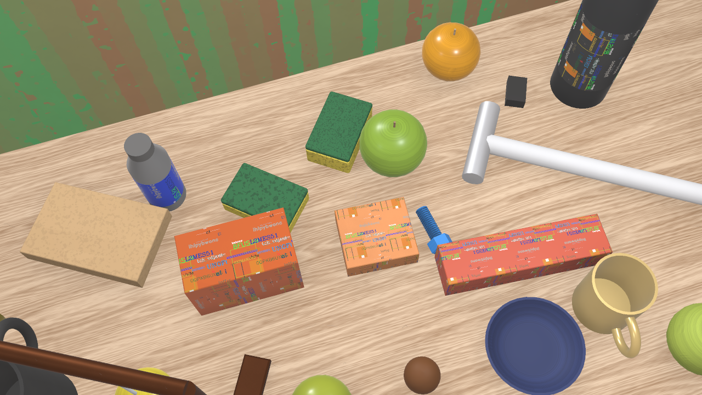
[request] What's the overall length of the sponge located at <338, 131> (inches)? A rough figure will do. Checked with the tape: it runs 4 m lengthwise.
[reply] I think there's been a mix-up: it looks like 4 inches, not 4 m.
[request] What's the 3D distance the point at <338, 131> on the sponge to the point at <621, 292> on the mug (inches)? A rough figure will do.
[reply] roughly 15 inches
